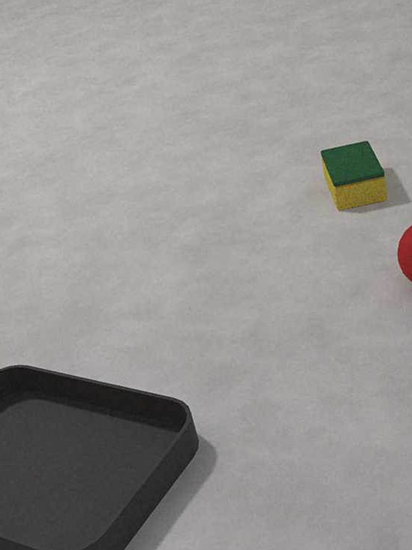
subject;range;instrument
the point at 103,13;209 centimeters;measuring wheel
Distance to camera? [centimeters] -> 209 centimeters
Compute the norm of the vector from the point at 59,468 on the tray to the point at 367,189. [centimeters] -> 51 centimeters
